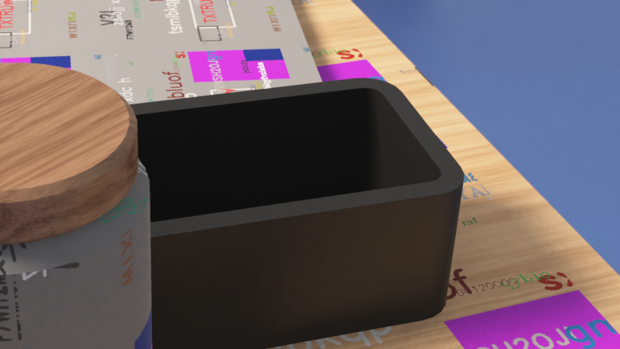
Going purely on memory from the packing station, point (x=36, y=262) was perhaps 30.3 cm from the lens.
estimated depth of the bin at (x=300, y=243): 41.9 cm
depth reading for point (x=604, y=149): 217.6 cm
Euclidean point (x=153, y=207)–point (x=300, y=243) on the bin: 8.6 cm
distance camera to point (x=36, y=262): 29.4 cm
